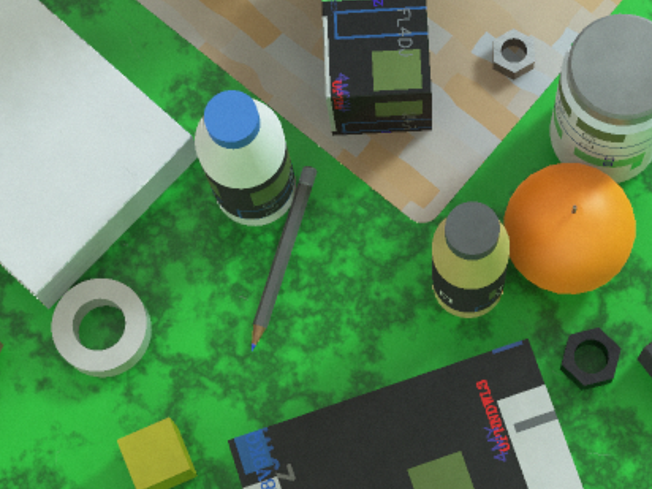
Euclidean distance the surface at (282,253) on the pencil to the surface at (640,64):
251 mm
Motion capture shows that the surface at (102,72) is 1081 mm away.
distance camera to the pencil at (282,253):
1075 mm
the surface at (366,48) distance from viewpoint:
1039 mm
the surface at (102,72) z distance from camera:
1081 mm
